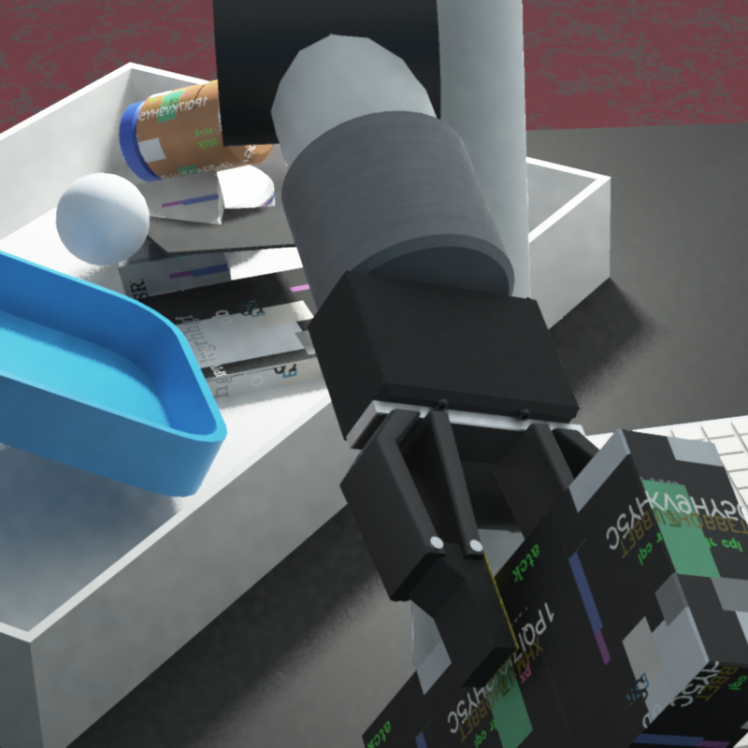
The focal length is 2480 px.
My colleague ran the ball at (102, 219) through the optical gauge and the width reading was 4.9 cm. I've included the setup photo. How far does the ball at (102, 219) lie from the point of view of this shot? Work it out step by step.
Actual size = 4.9 cm, as given
Edges: (69, 186), (135, 252)
Size in pixels = sqrt((135 - 69)^2 + (252 - 186)^2) = 93 px
Depth = focal length * actual size / size in pixels = 2480 * 4.9 / 93 = 130.7 cm
